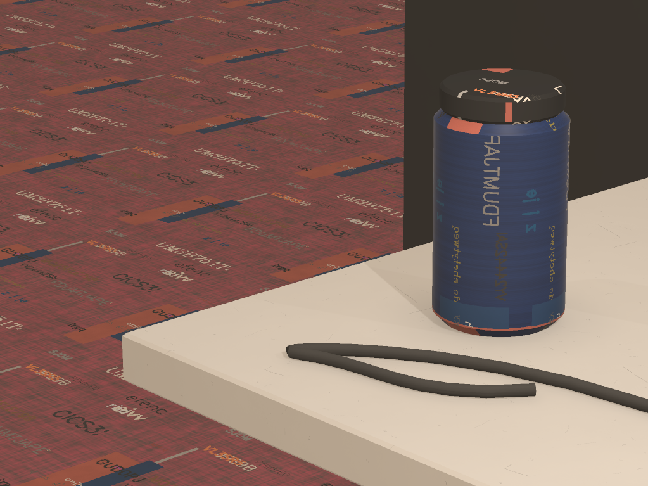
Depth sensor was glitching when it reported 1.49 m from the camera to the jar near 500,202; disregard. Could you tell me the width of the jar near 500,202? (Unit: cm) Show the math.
Depth: about 128.8 cm
Edge pixels: (432, 202), (567, 203)
Size in the image = sqrt((567 - 432)^2 + (203 - 202)^2) = 135 px
Focal length: about 2310 px
Real size = depth * size in the image / focal length = 128.8 * 135 / 2310 = 7.5 cm
